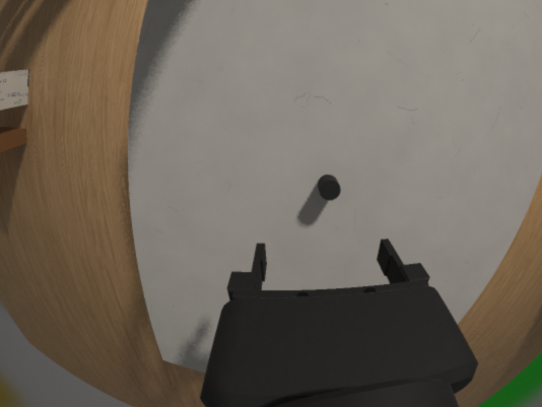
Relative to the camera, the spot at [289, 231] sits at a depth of 26.3 cm.
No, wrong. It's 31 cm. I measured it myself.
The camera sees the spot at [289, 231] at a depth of 31 cm.
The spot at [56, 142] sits 105.9 cm from the camera.
